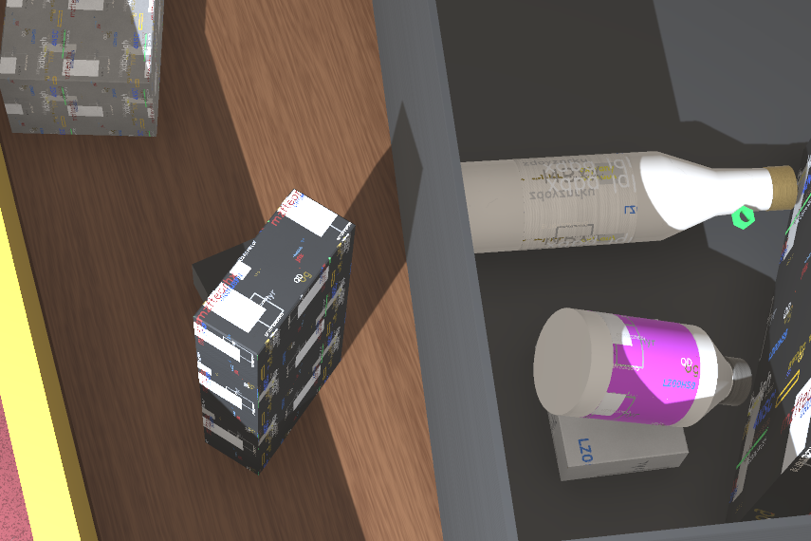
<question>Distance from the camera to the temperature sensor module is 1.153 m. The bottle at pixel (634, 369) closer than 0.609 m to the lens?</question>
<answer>no</answer>
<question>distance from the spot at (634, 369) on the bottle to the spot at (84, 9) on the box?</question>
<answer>0.429 m</answer>
